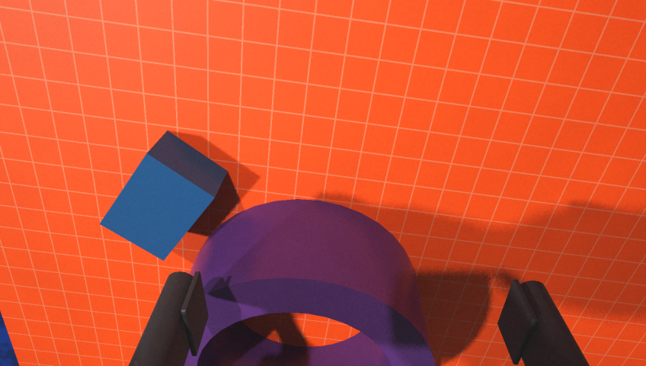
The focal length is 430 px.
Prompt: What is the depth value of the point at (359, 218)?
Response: 177 mm

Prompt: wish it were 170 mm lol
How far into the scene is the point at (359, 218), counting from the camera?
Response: 177 mm

